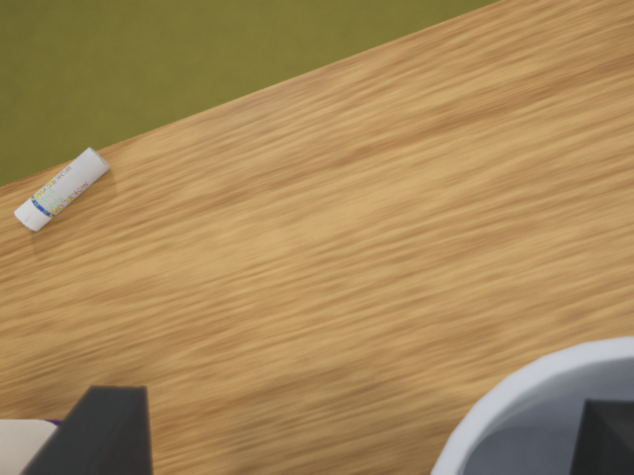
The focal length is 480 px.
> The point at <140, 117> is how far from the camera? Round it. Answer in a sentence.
The depth of the point at <140, 117> is 109 centimeters.
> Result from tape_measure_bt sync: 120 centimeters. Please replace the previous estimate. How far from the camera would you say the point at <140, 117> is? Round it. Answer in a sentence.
The camera sees the point at <140, 117> at a depth of 120 centimeters.
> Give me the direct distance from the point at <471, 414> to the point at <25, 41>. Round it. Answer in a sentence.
As the crow flies, the point at <471, 414> to the point at <25, 41> is 169 centimeters.
